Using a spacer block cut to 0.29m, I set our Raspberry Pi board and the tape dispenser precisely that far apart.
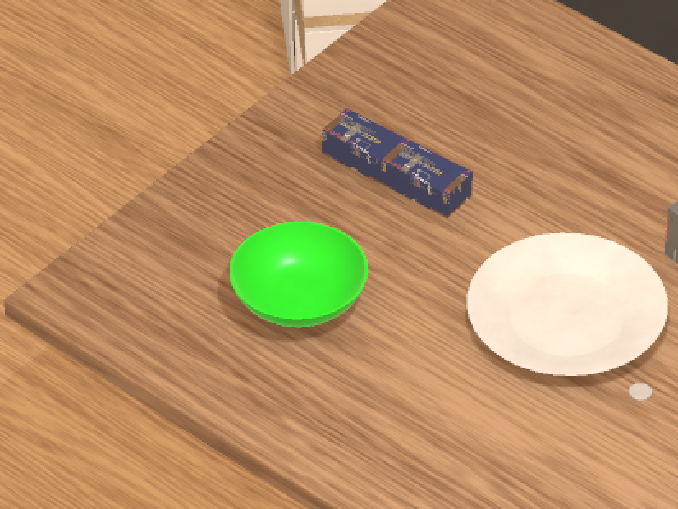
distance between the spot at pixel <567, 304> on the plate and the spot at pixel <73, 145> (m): 1.59
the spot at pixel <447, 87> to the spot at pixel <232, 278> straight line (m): 0.44
